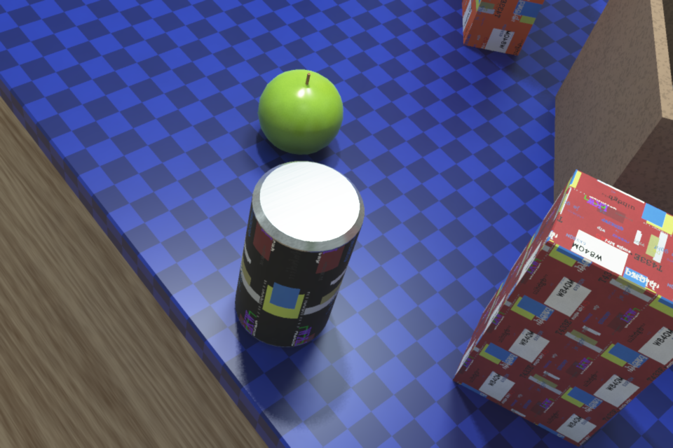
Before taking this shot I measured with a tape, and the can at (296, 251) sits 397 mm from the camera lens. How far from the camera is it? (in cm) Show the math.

Depth ≈ 39.7 cm (your figure)
No estimate is needed, so the answer is 39.7 cm.
